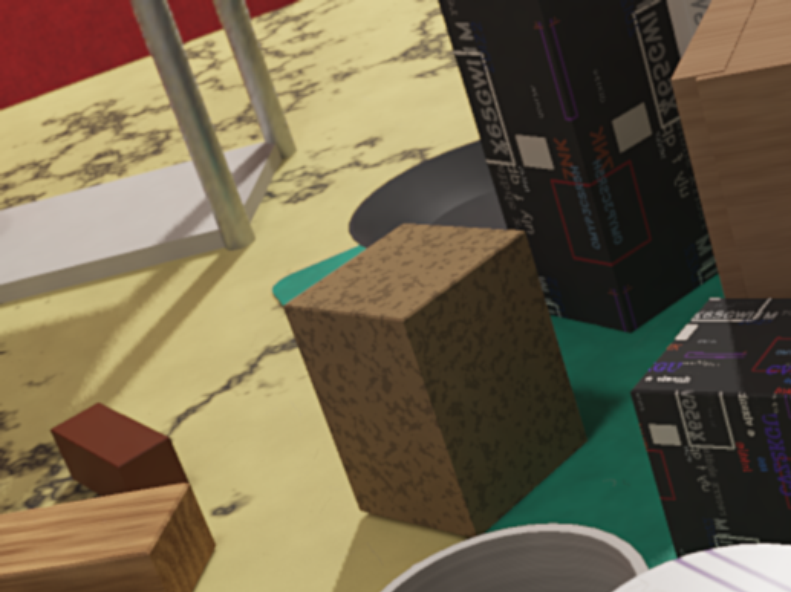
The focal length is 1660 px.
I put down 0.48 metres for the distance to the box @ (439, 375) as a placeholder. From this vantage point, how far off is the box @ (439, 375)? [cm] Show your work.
Actual span: about 9.5 cm
Edges: (326, 423), (555, 337)
Apparent span = sqrt((555 - 326)^2 + (423 - 337)^2) = 245 px
Depth = focal length * actual span / apparent span = 1660 * 9.5 / 245 = 64.4 cm
